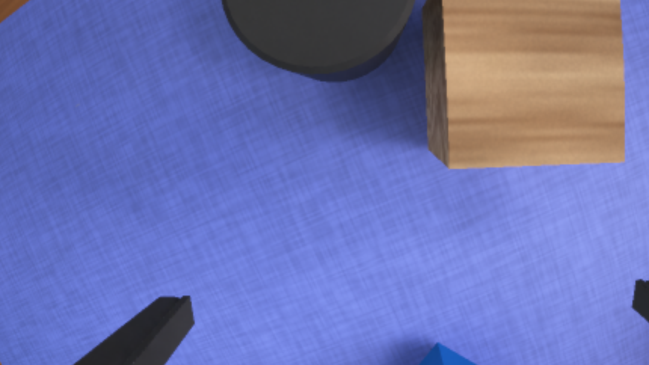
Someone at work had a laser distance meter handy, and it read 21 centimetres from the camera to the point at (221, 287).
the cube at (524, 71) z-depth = 13 centimetres
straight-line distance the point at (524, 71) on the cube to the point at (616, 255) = 11.4 centimetres
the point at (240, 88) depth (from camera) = 19.5 centimetres
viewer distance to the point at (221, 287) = 21 centimetres
